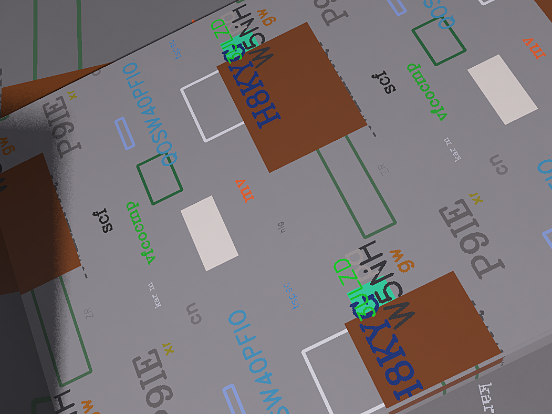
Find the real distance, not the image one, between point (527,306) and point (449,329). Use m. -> 0.023 m
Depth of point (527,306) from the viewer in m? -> 0.231 m
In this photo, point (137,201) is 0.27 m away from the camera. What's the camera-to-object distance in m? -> 0.27 m
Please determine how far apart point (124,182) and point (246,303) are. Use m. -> 0.063 m
